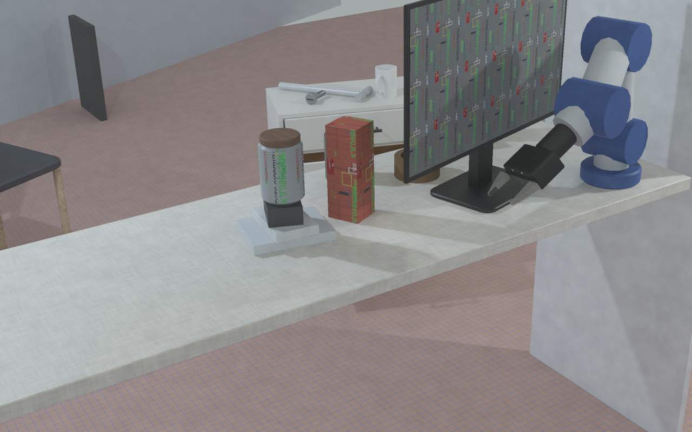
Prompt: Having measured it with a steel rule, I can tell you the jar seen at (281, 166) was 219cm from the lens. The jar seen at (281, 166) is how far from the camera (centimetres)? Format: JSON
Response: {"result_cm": 219}

